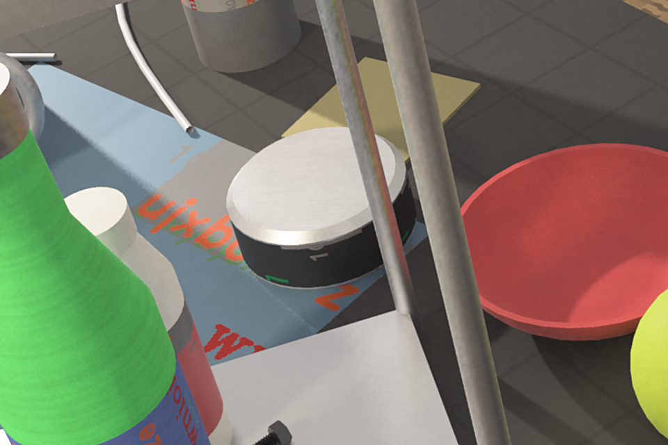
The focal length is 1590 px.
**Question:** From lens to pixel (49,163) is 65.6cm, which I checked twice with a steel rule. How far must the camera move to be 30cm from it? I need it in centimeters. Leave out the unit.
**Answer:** 35.6

